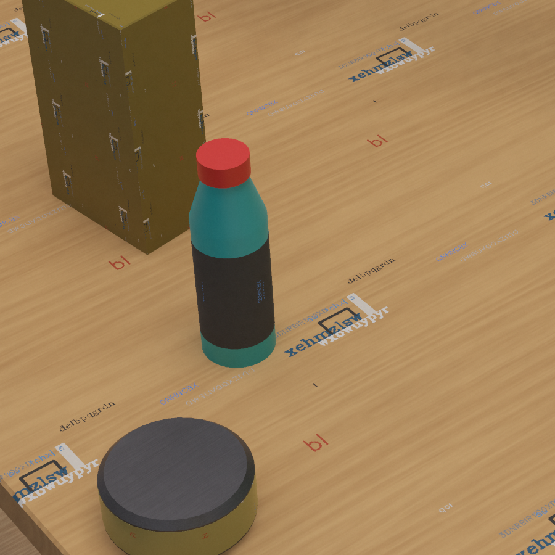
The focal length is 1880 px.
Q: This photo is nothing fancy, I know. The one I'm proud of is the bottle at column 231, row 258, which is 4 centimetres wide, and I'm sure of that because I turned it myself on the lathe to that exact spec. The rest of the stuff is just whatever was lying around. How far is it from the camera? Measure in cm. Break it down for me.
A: Real size = 4.0 cm (from the question)
Edges: (193, 256), (269, 249)
Size in pixels = √((269 - 193)² + (256 - 249)²) = 76 px
Distance from the camera = focal length · real size / size in pixels = 1880 · 4.0 / 76 = 98.9 cm
